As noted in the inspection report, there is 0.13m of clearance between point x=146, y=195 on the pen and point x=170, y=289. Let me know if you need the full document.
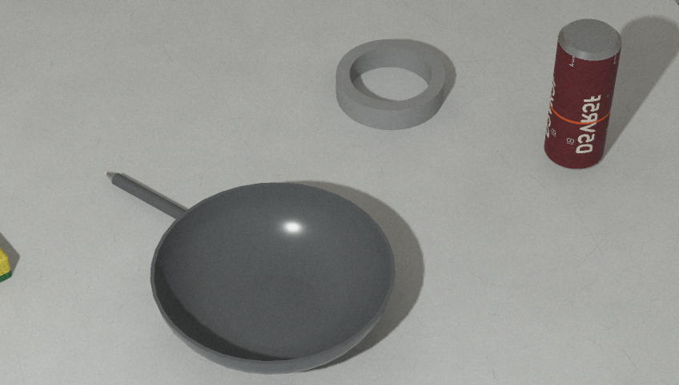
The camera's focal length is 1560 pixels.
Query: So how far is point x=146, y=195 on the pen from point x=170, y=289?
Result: 0.13m.
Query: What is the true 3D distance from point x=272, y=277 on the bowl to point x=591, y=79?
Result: 0.31m.
